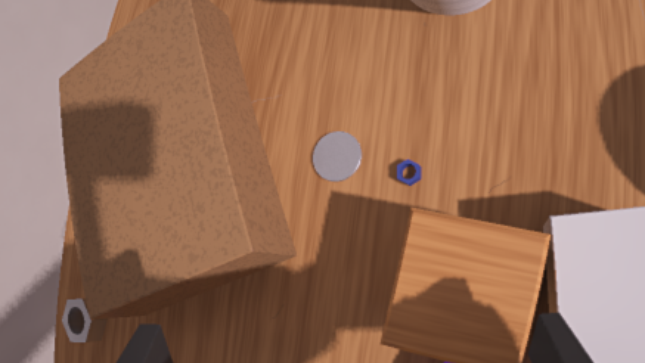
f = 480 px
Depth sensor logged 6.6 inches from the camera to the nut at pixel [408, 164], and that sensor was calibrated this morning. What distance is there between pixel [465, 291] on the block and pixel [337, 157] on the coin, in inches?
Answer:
around 3.1 inches
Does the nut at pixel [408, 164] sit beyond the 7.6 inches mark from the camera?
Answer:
no
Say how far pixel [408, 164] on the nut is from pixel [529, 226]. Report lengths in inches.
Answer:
around 1.9 inches
